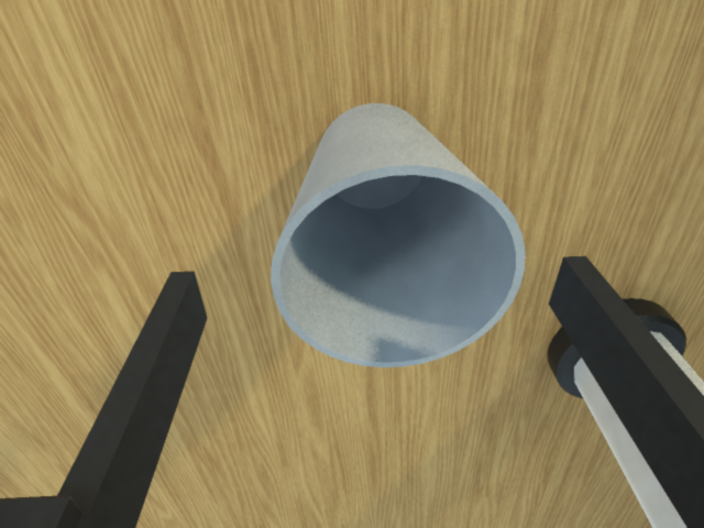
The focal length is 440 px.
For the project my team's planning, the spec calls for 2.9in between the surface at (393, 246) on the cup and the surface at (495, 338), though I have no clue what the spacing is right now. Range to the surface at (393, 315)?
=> Approximately 7.6in.
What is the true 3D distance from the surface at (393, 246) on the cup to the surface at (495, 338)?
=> That's roughly 5.7in.
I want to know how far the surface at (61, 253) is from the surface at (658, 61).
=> About 13.4in apart.
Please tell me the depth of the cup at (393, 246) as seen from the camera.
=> I'd say 8.8in.
